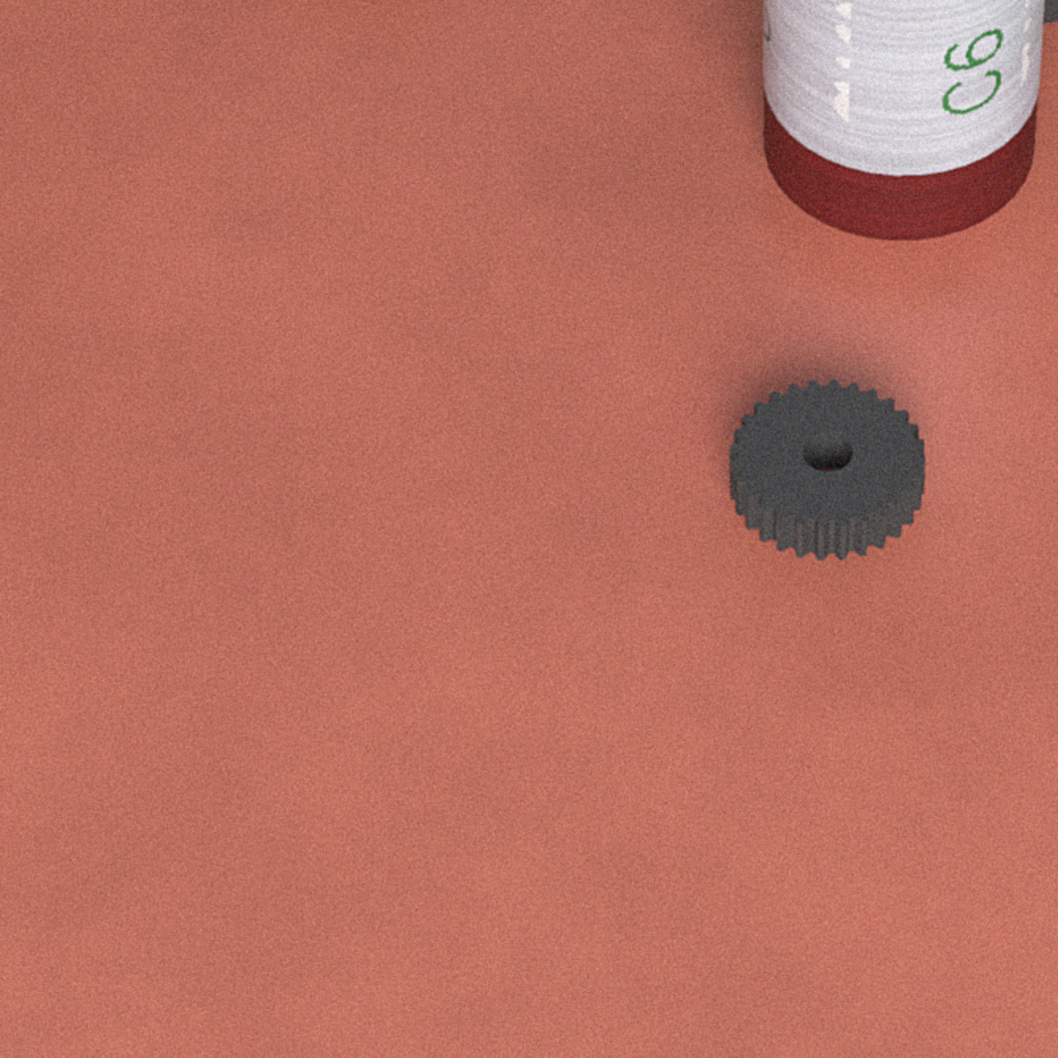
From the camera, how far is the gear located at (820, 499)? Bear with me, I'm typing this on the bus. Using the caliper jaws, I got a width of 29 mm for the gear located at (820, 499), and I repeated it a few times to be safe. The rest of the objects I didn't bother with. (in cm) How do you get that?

Real size = 2.9 cm, as given
Endpoints: (730, 470), (925, 470)
Apparent size = 925 - 730 = 195 px
Focal length ≈ 5520 px
Depth = focal length · real size / apparent size = 5520 · 2.9 / 195 = 82.1 cm
